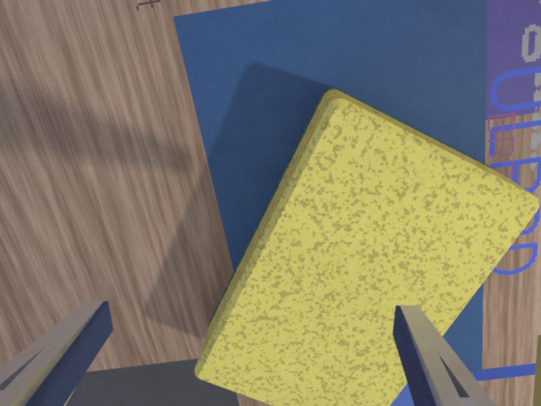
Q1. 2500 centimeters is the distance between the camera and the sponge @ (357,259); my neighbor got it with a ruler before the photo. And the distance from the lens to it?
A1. I think there's been a mix-up: it looks like 12.7 centimeters, not 2500 centimeters.

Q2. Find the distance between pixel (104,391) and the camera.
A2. 19.4 centimeters.

